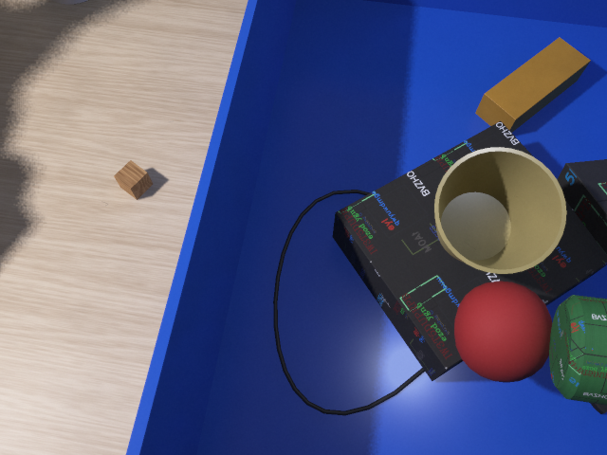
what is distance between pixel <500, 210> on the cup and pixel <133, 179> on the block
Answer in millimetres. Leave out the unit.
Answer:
342
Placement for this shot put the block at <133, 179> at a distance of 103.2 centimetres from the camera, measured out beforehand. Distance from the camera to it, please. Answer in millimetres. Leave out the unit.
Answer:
1032
